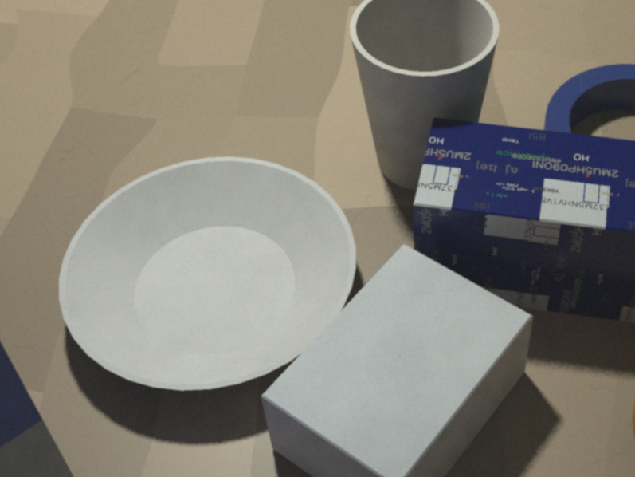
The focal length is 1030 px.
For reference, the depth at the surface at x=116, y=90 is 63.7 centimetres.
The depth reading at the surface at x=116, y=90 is 63.7 centimetres.
